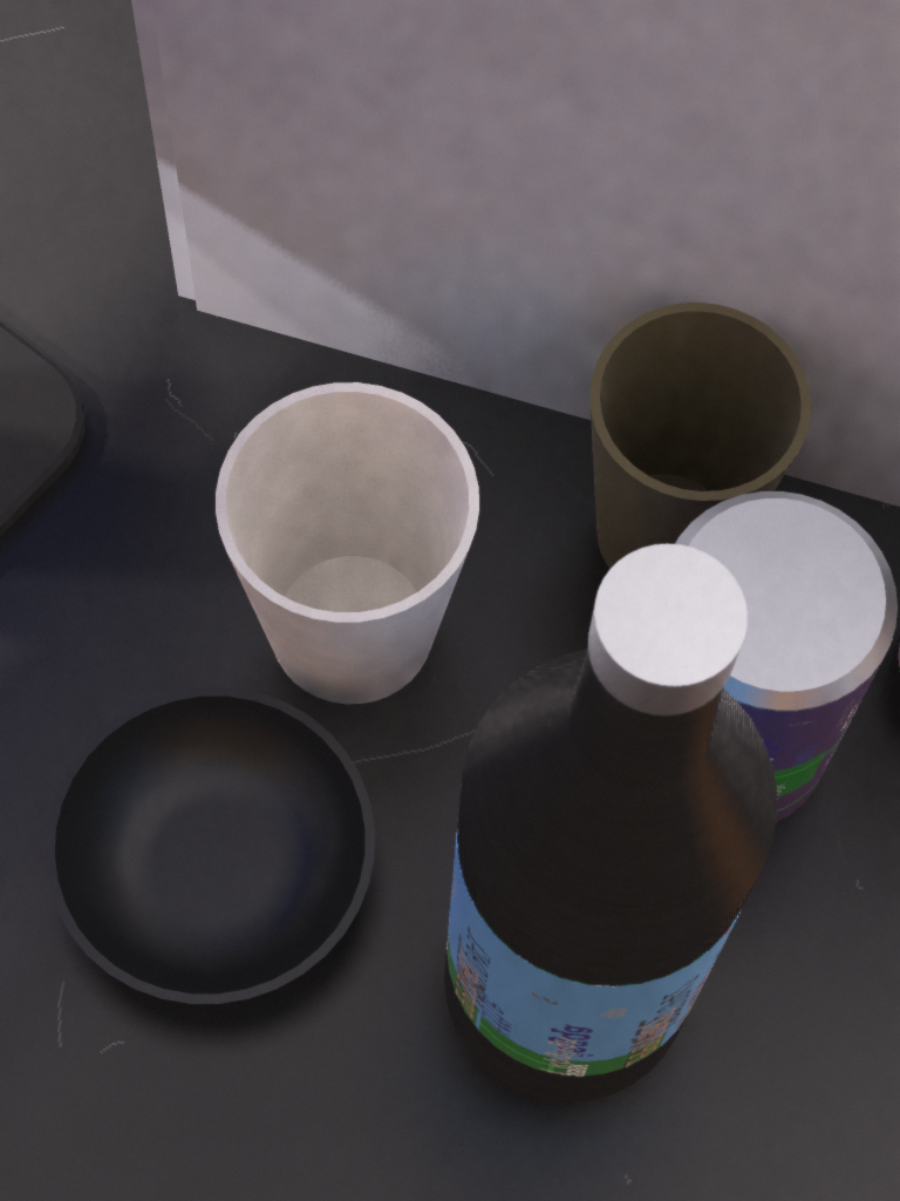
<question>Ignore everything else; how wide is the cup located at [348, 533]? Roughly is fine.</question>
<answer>Around 7 cm, I'd say.</answer>
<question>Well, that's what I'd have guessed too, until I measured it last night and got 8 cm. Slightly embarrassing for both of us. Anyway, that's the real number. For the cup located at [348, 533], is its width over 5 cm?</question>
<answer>yes</answer>
